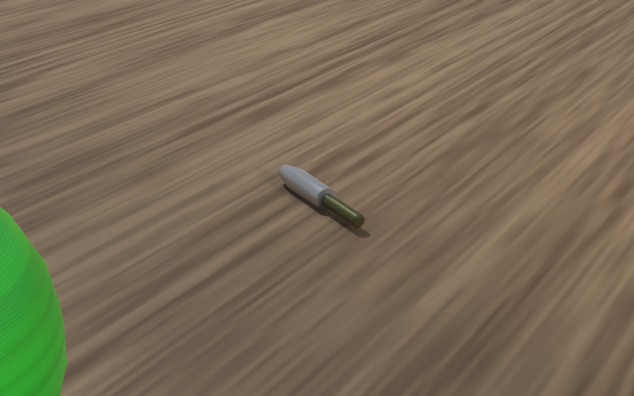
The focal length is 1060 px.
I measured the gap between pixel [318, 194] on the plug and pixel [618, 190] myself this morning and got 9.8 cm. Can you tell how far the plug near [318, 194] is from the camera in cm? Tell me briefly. 31 cm from the camera.
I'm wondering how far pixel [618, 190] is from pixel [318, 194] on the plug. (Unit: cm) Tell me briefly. Straight line: 9.8 cm.
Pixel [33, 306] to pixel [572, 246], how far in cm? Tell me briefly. Straight line: 17.5 cm.
